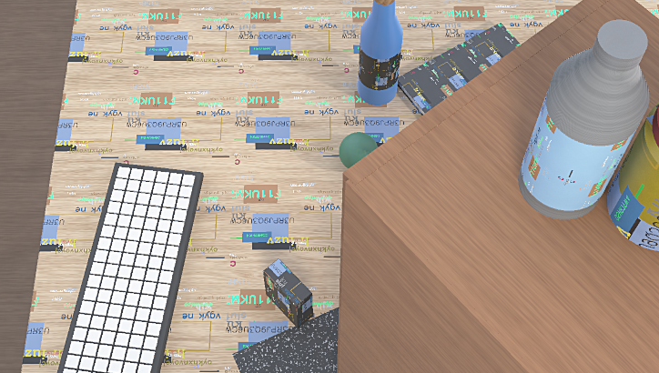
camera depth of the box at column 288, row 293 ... 1.21 m
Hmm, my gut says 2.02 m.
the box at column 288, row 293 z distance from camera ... 1.21 m
